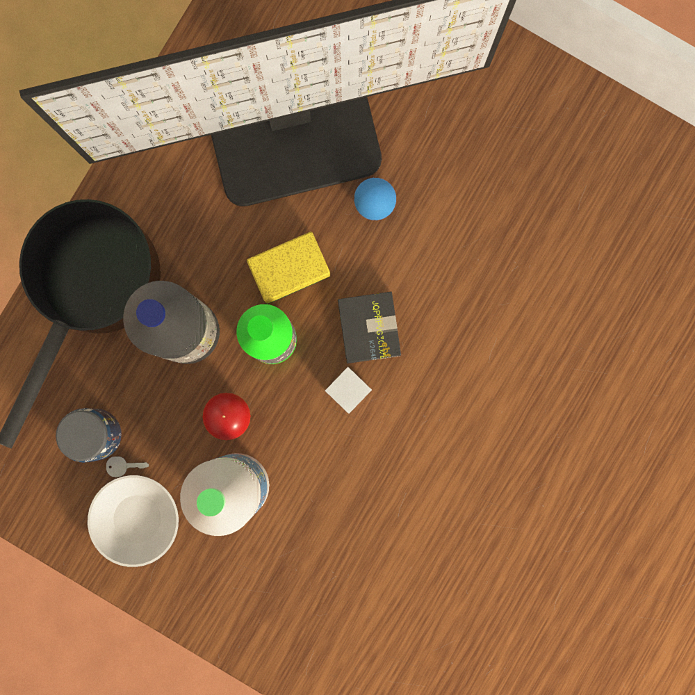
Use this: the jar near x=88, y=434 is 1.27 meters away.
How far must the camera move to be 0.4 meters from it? 0.87 meters
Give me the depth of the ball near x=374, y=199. around 1.32 meters
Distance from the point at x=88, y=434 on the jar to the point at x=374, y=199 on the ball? around 0.4 meters
